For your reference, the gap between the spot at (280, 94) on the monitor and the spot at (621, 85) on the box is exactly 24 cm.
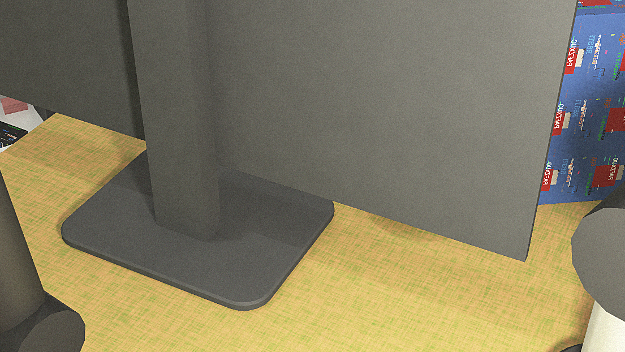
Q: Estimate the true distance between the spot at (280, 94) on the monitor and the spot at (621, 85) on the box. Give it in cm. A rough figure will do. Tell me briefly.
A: It comes to 24 cm.
